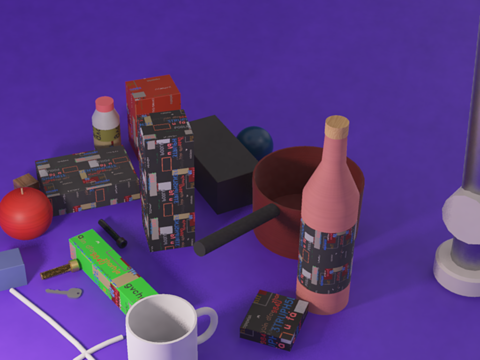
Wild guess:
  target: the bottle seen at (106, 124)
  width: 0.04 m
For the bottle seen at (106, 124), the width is 0.05 m.
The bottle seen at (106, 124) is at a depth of 1.68 m.
